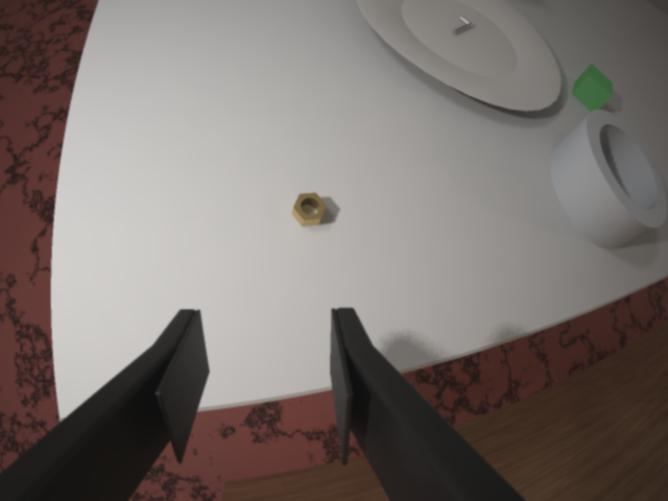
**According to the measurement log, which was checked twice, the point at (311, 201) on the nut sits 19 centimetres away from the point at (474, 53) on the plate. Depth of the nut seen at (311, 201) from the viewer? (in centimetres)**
18

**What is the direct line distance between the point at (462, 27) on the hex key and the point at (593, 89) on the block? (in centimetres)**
13

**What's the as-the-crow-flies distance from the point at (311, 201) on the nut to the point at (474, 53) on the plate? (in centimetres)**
19

